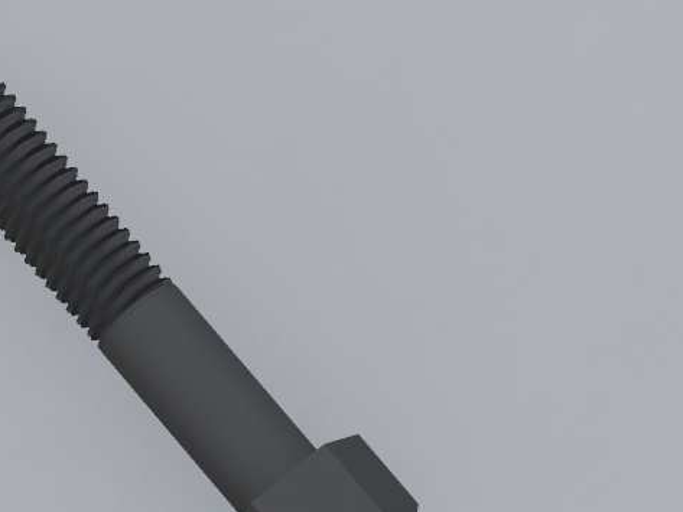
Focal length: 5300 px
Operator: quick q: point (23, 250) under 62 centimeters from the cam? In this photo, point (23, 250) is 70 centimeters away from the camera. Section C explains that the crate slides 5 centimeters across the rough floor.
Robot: No.
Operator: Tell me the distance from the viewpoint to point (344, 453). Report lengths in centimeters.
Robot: Point (344, 453) has a depth from the camera of 68 centimeters.
